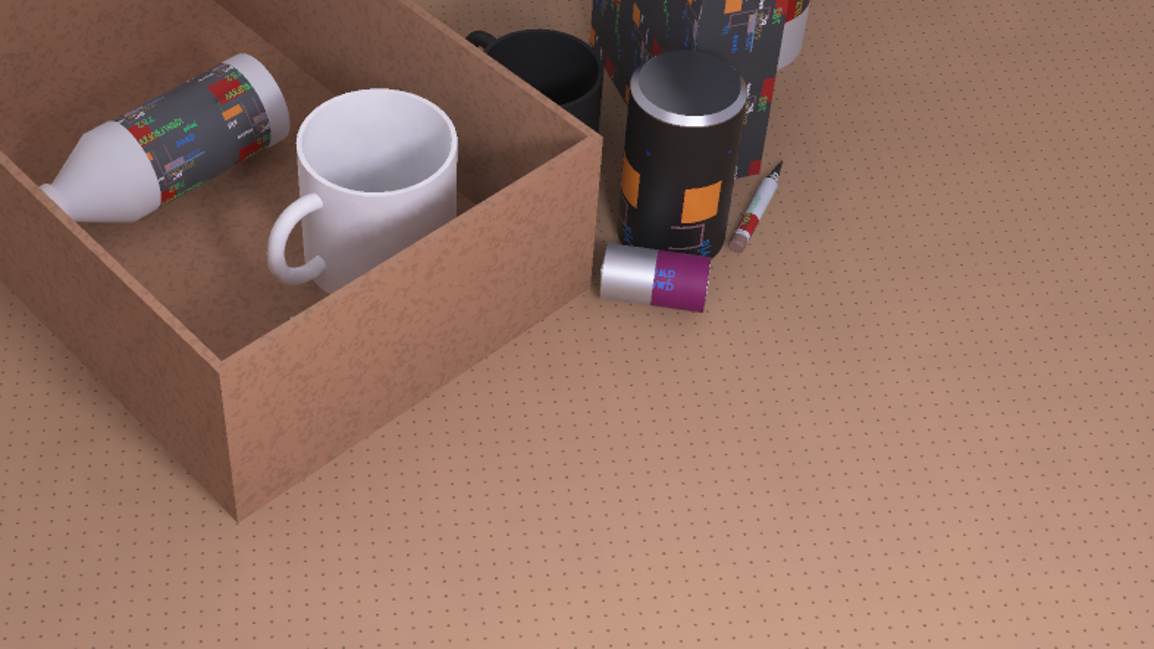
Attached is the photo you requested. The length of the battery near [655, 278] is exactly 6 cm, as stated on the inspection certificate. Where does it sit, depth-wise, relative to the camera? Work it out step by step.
Actual size = 6.0 cm (given)
Endpoints: (601, 269), (707, 285)
Size in the image = √((707 - 601)² + (285 - 269)²) = 107 px
Focal length ≈ 1840 px
Distance from the camera = focal length × actual size / size in the image = 1840 × 6.0 / 107 = 103.2 cm
